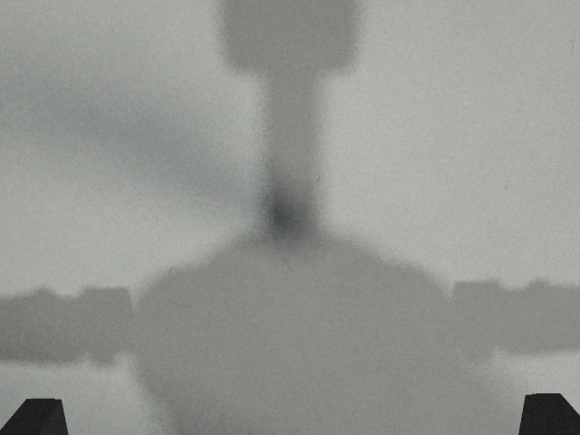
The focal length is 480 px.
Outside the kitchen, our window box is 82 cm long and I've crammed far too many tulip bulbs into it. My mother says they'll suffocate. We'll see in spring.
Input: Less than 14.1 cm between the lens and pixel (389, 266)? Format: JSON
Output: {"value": false}
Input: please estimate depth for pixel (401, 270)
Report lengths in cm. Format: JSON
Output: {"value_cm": 17.6}
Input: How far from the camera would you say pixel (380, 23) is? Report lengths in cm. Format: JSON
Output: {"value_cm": 14.7}
